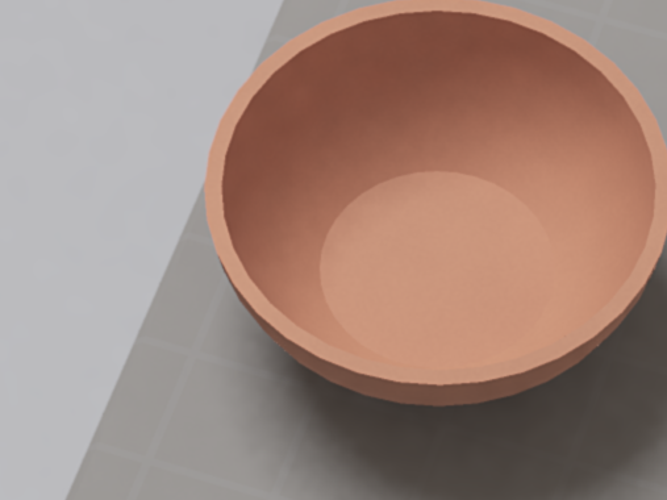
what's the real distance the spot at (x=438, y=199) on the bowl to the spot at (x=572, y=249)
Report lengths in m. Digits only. 0.027
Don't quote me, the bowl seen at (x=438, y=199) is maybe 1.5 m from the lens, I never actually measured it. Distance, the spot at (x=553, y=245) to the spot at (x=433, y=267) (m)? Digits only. 0.022
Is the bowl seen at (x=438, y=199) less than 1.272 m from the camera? yes
